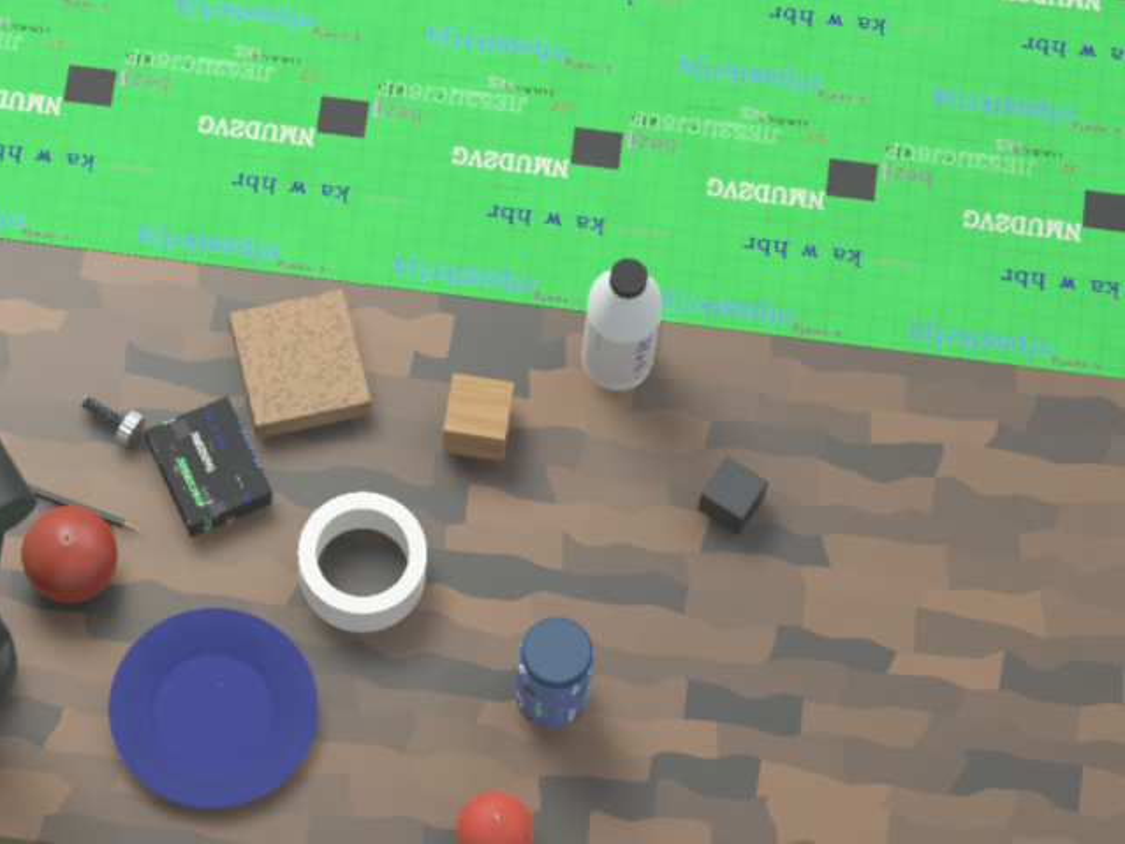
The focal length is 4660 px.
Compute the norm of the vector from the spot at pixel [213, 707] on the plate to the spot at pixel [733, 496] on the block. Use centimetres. 45
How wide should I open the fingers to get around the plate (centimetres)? 17
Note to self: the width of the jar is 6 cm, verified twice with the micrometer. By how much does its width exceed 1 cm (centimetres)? 5
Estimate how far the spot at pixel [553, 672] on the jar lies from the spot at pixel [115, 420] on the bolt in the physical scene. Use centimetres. 47
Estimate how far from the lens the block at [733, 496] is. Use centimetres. 401
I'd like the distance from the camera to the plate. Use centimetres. 398
